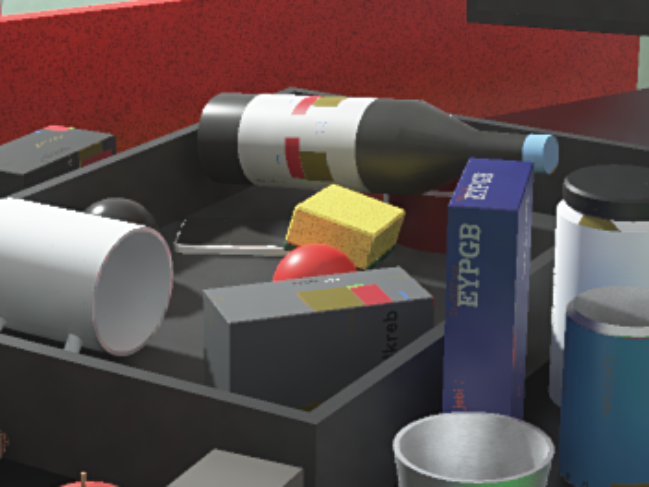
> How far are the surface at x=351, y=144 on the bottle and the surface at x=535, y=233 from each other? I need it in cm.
It comes to 19cm.
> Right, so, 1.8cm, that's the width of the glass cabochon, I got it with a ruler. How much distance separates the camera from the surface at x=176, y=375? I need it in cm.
Roughly 122.2cm.
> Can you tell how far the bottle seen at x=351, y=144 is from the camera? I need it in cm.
It's 141.1cm away.
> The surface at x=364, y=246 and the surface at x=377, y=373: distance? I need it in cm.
26.5cm
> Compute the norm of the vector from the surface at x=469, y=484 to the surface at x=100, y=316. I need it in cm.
roughly 43.8cm
